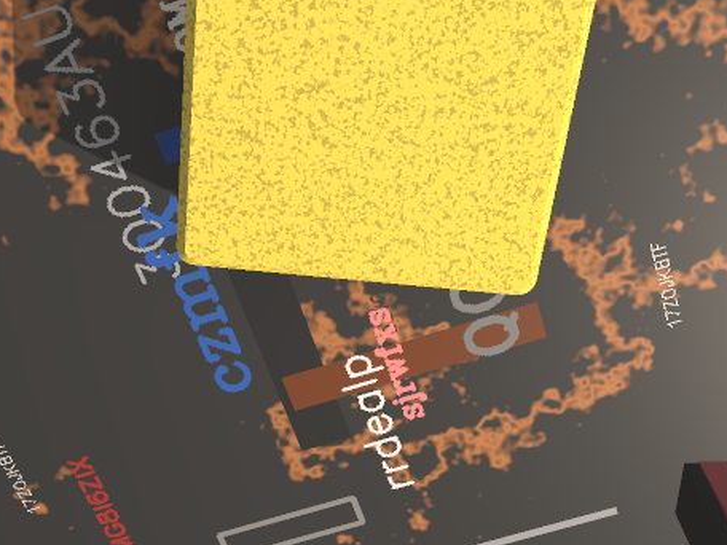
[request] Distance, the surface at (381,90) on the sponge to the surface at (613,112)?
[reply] 66 mm
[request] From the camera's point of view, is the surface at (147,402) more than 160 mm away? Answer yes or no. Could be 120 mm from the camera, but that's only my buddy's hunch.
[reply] Yes
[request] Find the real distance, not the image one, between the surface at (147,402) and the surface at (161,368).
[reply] 11 mm
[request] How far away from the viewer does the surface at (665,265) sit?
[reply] 243 mm
